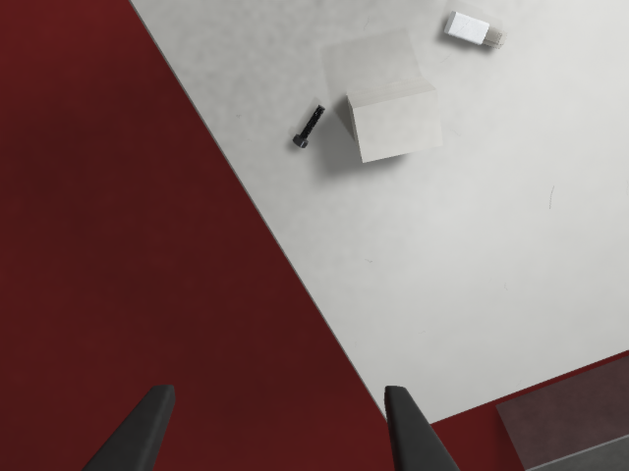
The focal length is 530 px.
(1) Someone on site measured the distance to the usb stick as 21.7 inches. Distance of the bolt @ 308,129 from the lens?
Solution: About 15.6 inches
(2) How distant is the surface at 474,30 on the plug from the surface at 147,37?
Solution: About 40 inches
